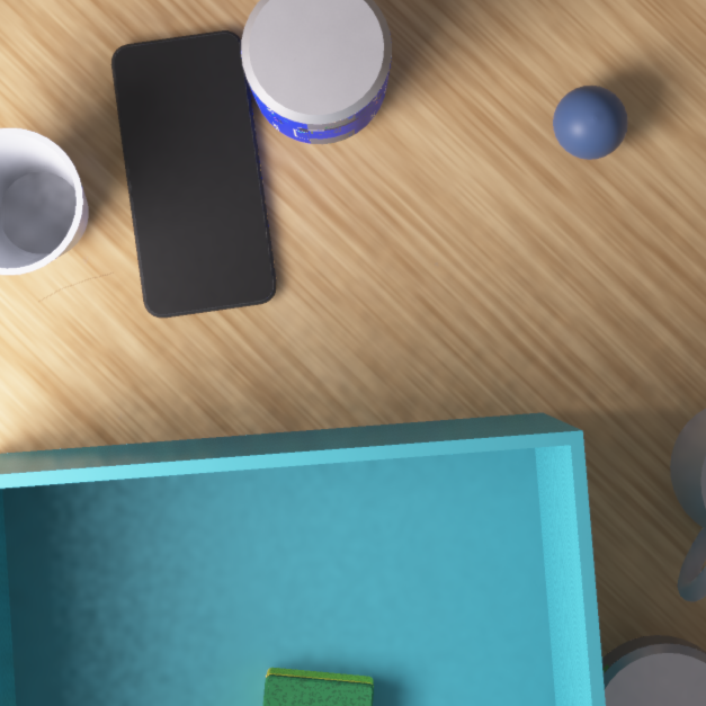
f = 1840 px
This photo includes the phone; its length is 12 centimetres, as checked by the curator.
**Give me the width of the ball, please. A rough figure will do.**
~3 centimetres

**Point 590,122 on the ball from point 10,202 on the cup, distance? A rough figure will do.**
~25 centimetres

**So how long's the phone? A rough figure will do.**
12 centimetres

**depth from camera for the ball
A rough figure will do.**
~78 centimetres

